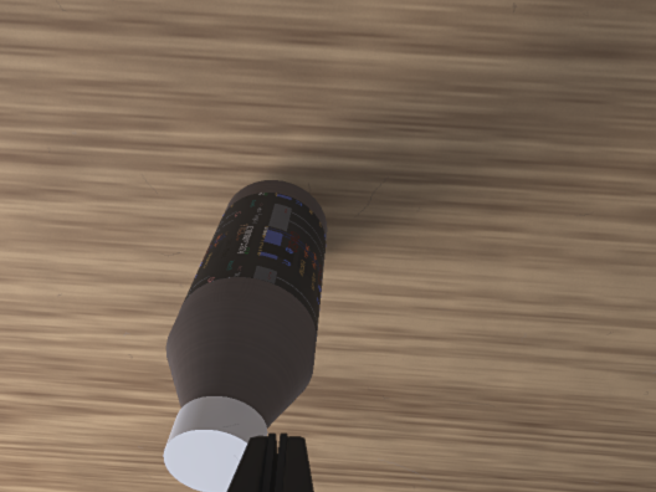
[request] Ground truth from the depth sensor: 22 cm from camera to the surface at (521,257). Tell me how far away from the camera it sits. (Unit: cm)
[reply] 22
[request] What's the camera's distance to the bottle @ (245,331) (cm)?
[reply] 13.8
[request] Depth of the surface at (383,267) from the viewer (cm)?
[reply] 22.6
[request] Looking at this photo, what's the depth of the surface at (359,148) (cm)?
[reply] 19.9
